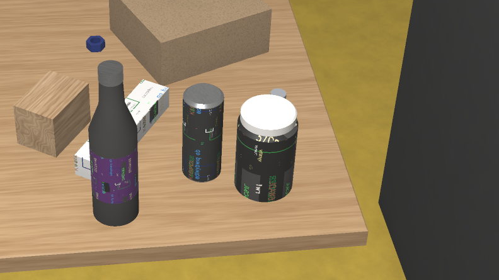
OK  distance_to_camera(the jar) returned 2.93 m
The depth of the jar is 2.93 m.
